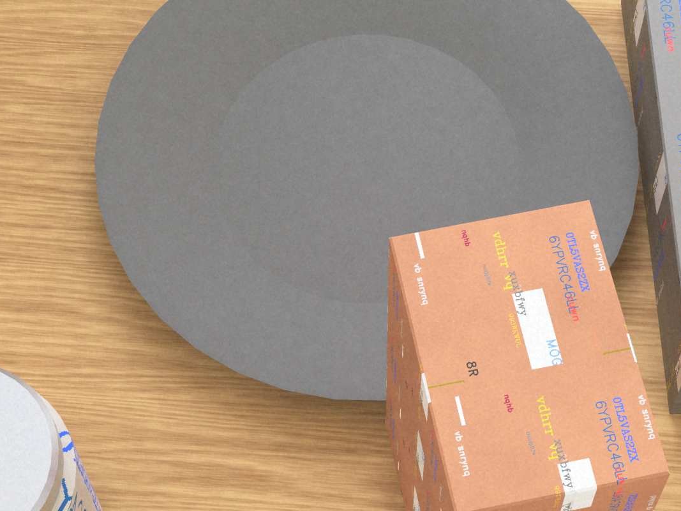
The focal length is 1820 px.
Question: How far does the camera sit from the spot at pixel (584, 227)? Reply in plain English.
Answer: The depth is 571 mm.

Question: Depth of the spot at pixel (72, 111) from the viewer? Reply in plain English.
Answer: It's about 787 mm away.

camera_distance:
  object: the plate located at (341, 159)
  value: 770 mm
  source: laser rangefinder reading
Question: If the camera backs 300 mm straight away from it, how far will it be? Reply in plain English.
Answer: It works out to 1070 mm.

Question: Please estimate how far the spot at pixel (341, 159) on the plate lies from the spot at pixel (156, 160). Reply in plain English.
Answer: I get 78 mm.

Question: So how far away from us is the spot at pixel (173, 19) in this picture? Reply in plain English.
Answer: Depth: 786 mm.

